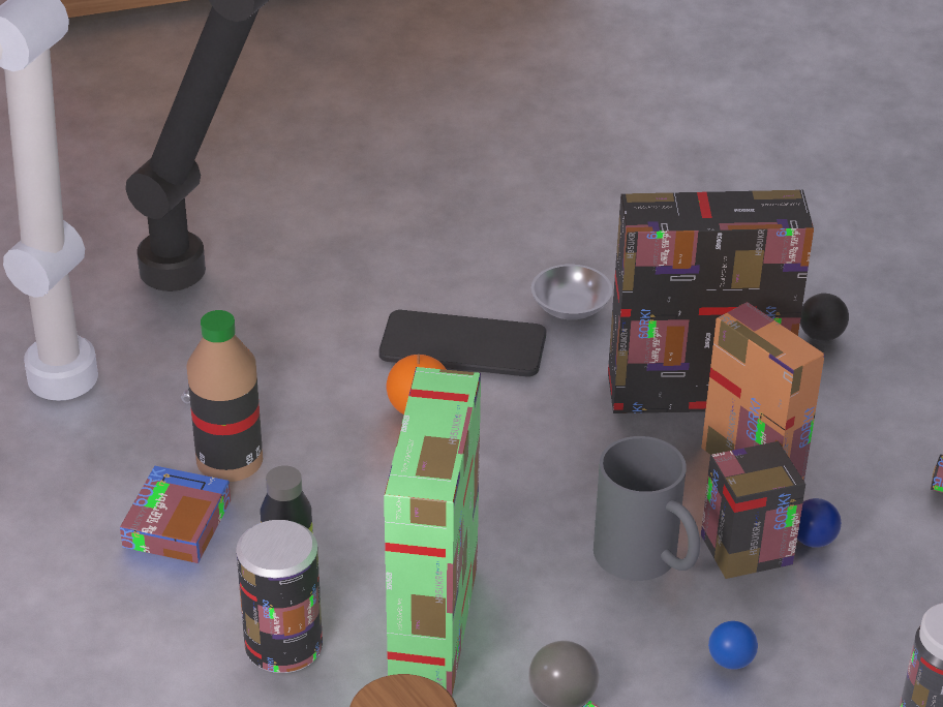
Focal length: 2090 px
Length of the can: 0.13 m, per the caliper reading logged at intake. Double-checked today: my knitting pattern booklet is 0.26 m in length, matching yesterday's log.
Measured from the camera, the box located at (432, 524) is 1.57 m away.
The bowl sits 2.08 m from the camera.
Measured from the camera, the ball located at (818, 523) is 1.78 m away.
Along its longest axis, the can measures 0.13 m.
